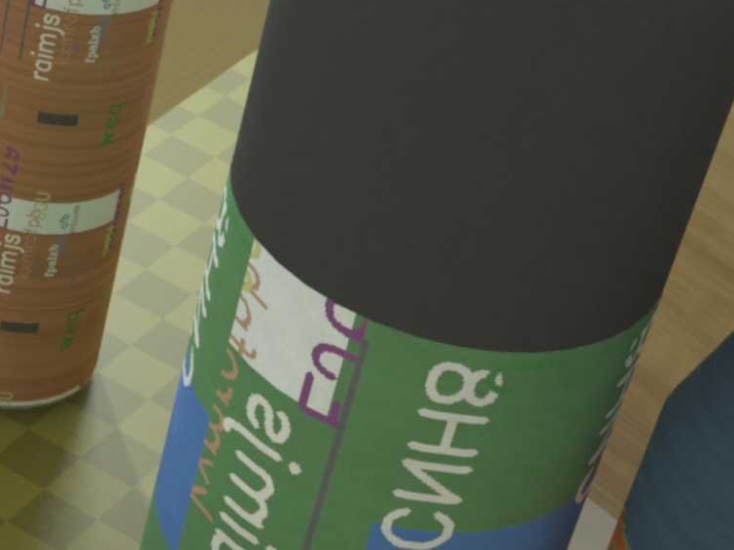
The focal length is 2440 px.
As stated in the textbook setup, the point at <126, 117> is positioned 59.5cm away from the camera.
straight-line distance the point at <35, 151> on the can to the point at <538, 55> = 21.1cm.
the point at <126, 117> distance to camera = 59.5cm.
